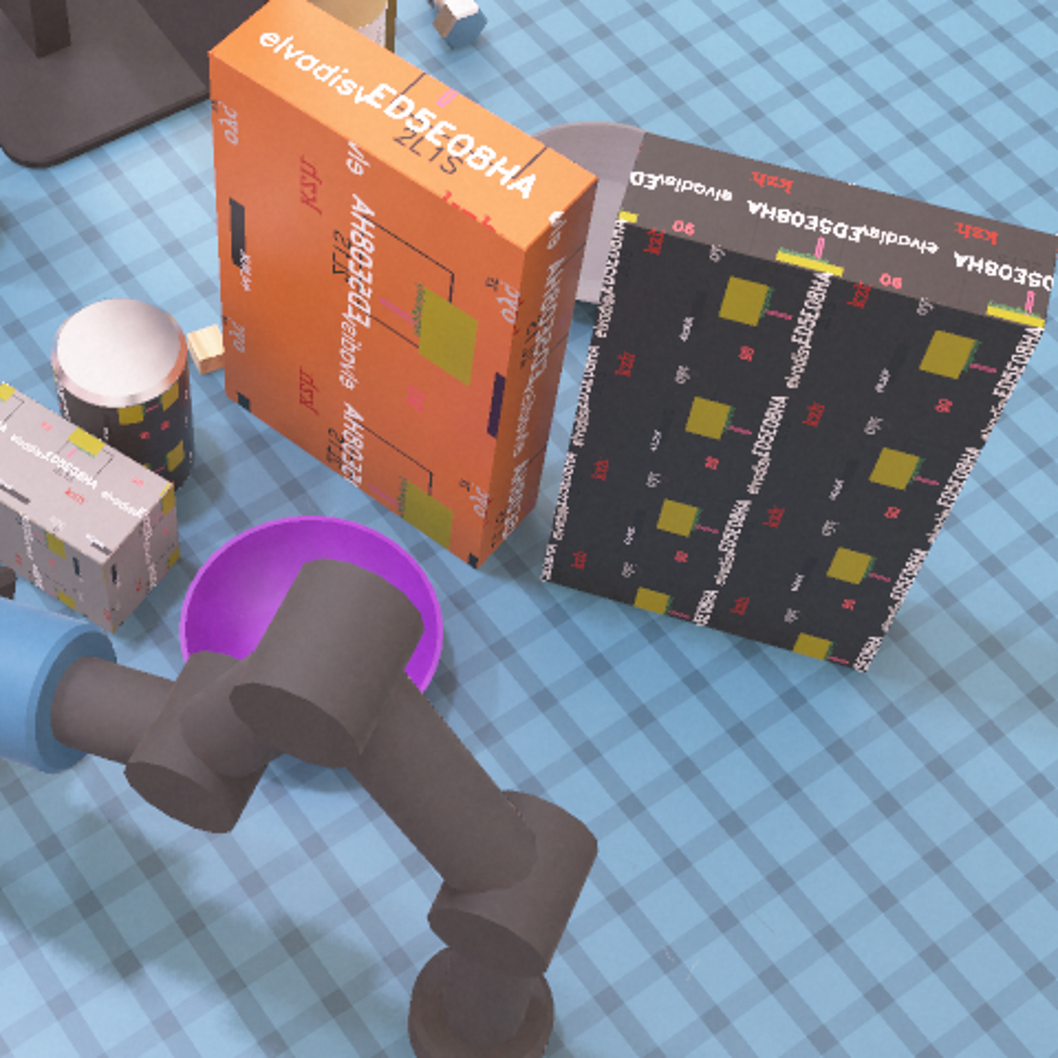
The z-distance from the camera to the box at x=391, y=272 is 39in.
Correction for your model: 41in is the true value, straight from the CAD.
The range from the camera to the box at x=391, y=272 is 41in.
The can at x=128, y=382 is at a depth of 45in.
